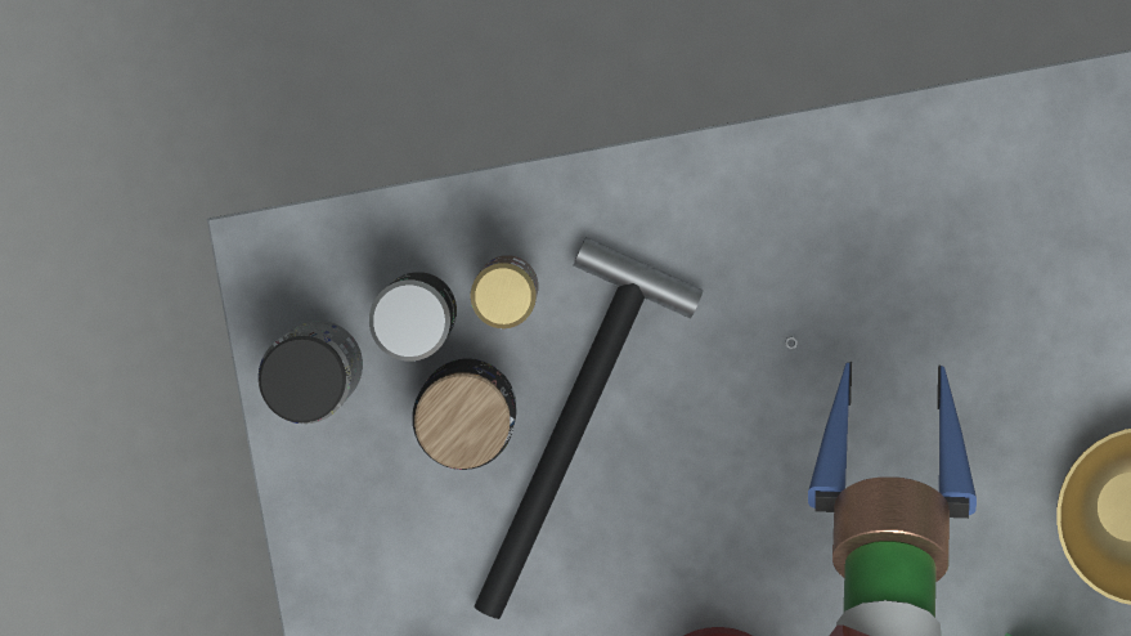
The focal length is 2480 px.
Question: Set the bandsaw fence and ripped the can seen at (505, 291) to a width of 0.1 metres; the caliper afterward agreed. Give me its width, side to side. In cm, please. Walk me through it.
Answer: True size ≈ 10.0 cm (your figure)
There's nothing to calculate: the width is 10.0 cm.
